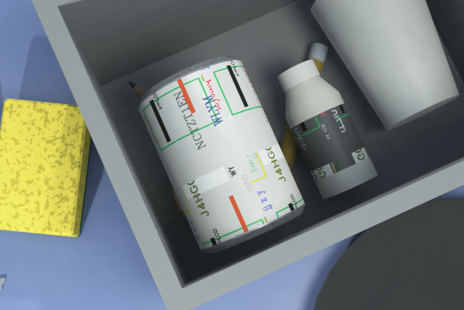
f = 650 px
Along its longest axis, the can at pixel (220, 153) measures 4.3 in.
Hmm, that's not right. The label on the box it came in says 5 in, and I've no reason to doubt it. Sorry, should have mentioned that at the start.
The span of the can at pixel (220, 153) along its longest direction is 5 in.
